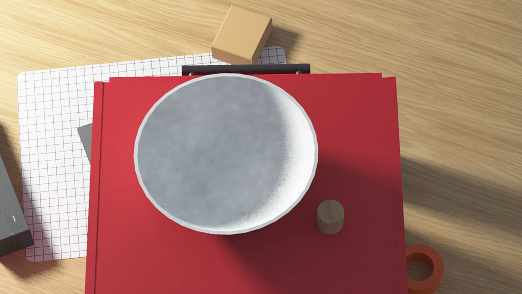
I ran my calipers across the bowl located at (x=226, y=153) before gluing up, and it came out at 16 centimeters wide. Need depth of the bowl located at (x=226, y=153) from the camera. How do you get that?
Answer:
True span = 16.0 cm (from the question)
Endpoints: (134, 153), (317, 153)
Span in pixels = 317 − 134 = 183 px
Focal length ≈ 1710 px
Distance = focal length × true span / span in pixels = 1710 × 16.0 / 183 = 149.5 cm
